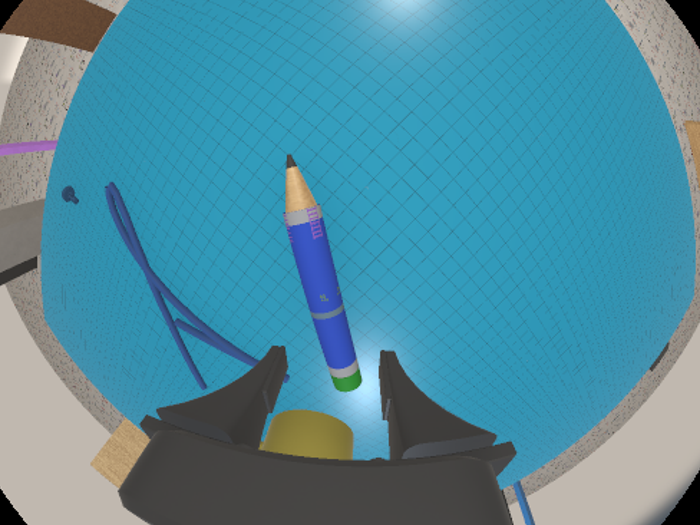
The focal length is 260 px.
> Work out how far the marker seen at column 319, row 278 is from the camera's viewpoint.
12.5 centimeters
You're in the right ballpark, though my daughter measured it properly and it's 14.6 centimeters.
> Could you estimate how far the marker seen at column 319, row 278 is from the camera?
14.6 centimeters
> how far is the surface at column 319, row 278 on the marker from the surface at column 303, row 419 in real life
14.8 centimeters
